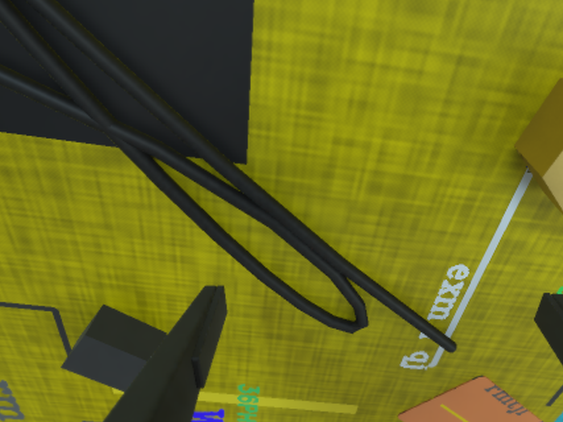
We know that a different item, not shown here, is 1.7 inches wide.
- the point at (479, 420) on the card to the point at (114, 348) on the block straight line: 7.3 inches.
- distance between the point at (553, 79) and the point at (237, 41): 3.5 inches.
